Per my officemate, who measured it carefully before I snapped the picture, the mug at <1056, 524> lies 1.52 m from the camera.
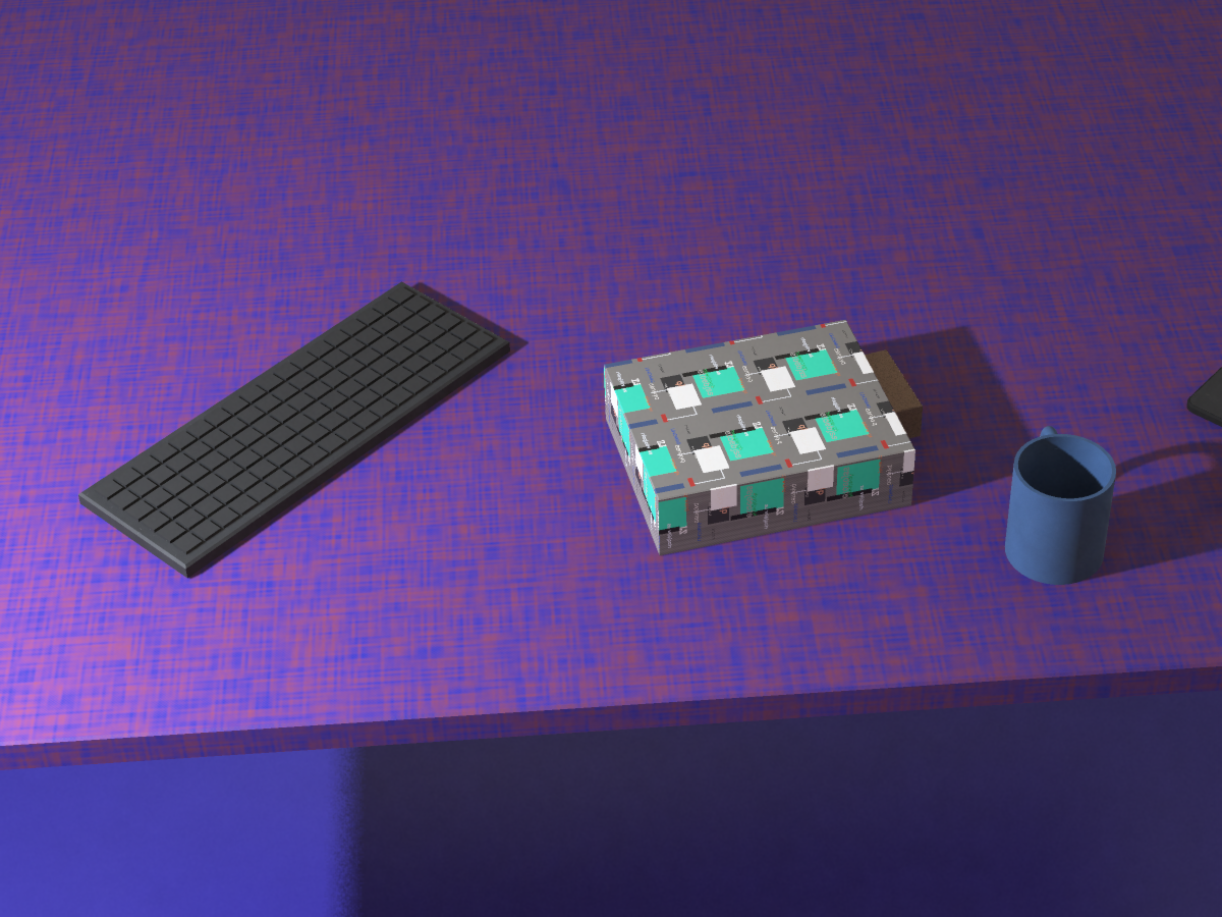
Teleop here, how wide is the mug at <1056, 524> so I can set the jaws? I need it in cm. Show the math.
Depth = 152.0 cm, as given
Edge pixels: (1010, 499), (1109, 513)
Apparent span = √((1109 − 1010)² + (513 − 499)²) = 100 px
Focal length ≈ 2440 px
Actual span = depth × apparent span / focal length = 152.0 × 100 / 2440 = 6.2 cm
